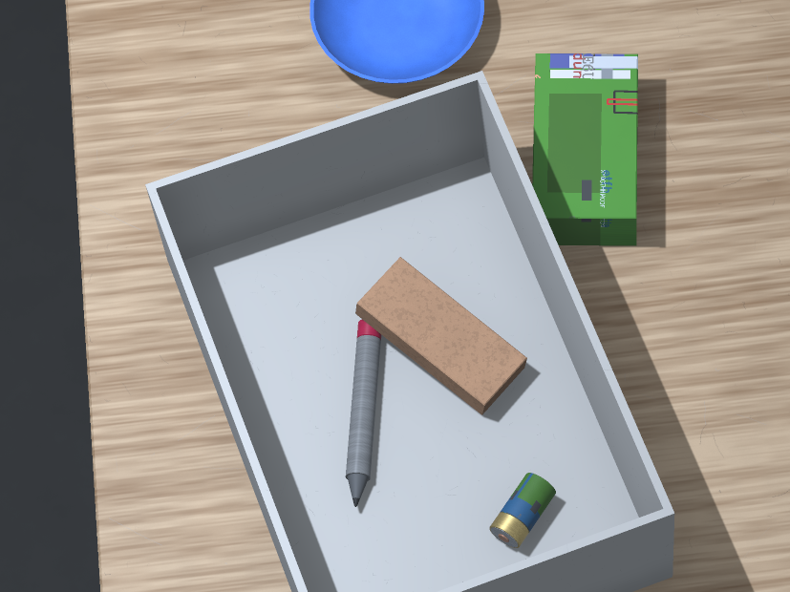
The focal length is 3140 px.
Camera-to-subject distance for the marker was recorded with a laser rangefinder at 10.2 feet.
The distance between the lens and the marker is 10.2 feet.
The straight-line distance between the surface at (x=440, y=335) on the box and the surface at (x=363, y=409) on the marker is 0.3 feet.
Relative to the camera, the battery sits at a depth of 10 feet.
